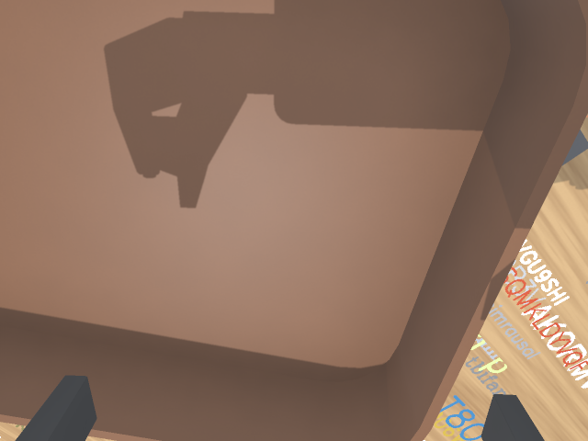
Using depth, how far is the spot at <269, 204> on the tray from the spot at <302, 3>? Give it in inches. 2.9
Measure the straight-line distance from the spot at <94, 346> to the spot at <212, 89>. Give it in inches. 5.4
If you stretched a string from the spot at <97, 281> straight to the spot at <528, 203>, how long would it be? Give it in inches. 6.9
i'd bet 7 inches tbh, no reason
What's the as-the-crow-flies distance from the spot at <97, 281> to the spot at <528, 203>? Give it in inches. 6.9
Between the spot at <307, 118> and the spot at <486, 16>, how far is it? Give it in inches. 2.7
